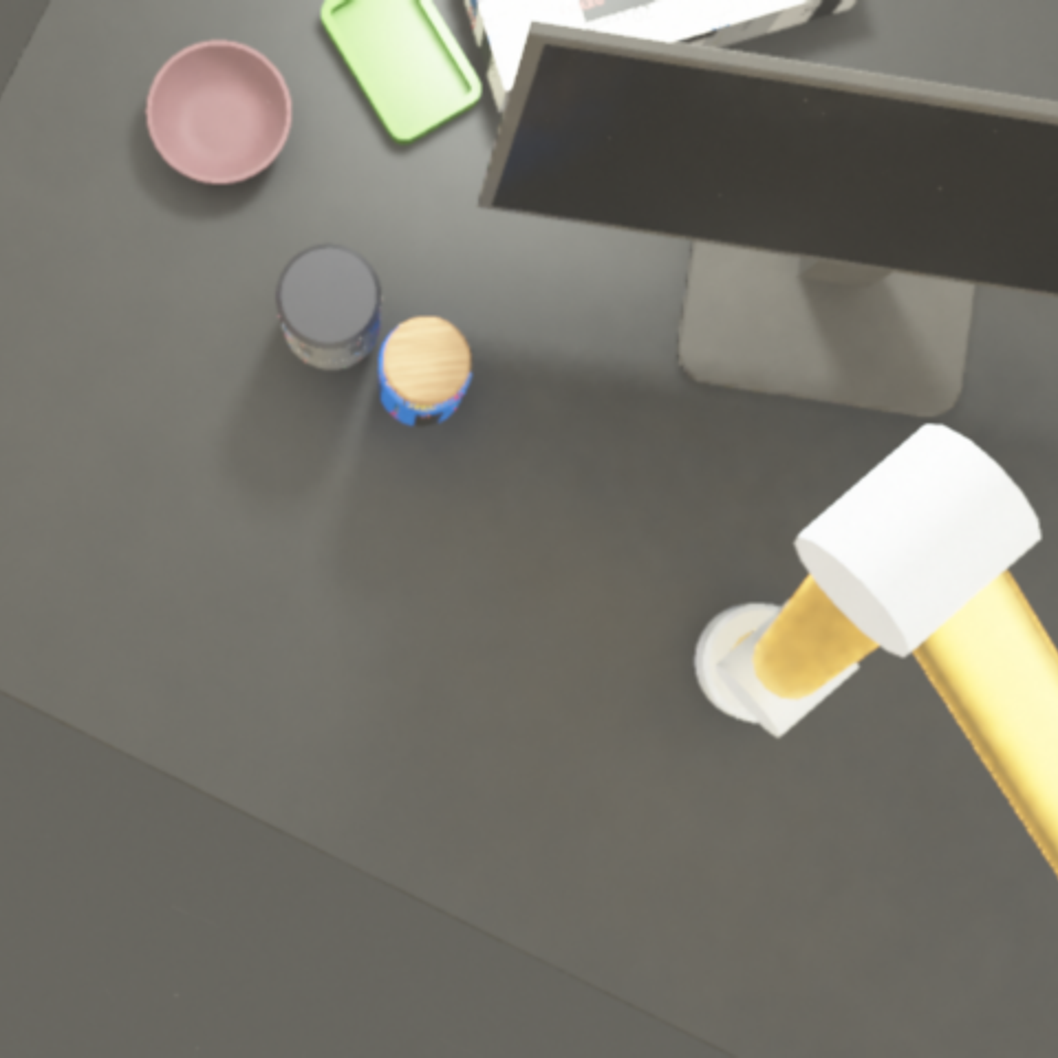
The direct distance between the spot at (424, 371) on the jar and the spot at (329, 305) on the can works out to 8.3 centimetres.
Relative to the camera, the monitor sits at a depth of 96.4 centimetres.
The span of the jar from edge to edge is 6.2 centimetres.
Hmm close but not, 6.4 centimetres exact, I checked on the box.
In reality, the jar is 6.4 centimetres wide.
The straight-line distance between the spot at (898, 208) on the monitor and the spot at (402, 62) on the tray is 44.5 centimetres.
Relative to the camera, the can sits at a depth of 114.8 centimetres.
